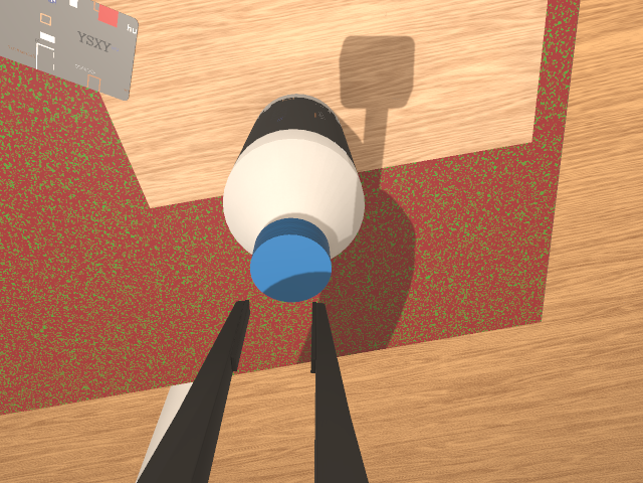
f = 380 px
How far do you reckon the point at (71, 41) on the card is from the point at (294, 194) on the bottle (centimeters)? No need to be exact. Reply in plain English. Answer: That's roughly 21 cm.
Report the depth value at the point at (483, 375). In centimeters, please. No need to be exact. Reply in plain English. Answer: Maybe 150 cm.
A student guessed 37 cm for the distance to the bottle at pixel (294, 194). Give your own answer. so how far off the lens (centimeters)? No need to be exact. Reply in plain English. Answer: Maybe 15 cm.
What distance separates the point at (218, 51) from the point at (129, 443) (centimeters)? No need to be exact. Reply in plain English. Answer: Estimated: 185 cm.
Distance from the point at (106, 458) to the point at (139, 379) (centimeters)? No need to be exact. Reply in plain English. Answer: Somewhere around 167 cm.
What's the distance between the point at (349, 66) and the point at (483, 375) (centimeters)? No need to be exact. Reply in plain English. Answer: ~152 cm
